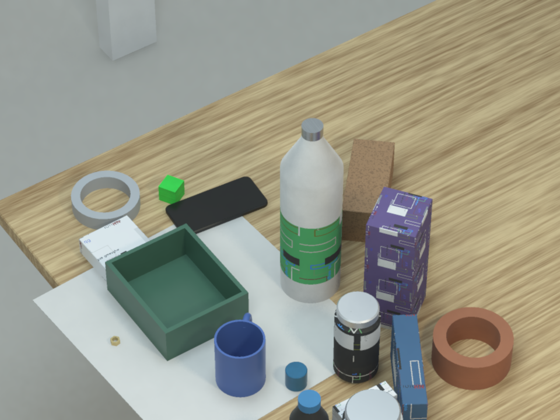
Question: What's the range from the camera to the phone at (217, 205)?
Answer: roughly 3.18 m

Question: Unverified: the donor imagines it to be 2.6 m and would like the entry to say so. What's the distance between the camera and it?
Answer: roughly 3.18 m

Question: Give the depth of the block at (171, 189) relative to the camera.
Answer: roughly 3.18 m

